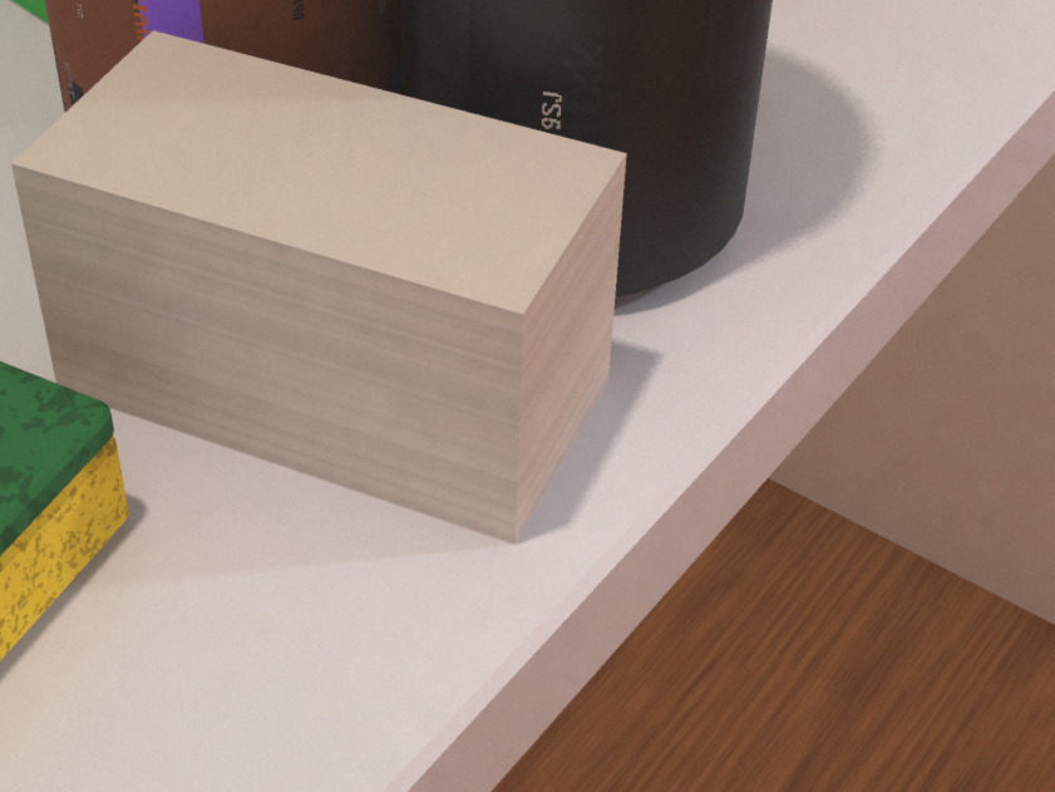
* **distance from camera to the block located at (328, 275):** 27.7 cm.
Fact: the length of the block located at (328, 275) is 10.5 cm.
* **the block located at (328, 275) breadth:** 6.7 cm.
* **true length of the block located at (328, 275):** 10.5 cm.
